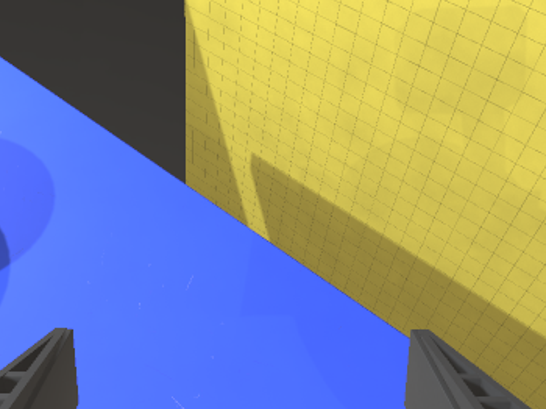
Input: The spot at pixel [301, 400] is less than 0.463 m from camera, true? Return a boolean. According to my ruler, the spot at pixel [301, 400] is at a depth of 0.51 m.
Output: False
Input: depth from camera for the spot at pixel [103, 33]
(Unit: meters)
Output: 2.707 m
